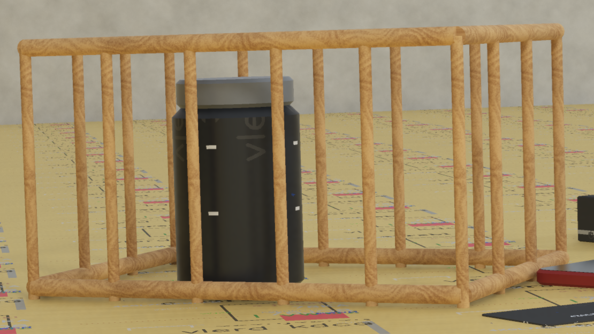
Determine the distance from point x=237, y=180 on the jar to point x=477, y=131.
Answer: Approx. 17.7 cm
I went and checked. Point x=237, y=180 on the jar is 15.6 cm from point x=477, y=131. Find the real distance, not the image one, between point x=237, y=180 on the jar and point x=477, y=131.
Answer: 15.6 cm
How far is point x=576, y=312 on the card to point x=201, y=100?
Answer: Approx. 20.7 cm
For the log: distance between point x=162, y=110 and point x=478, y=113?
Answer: Approx. 216.8 cm
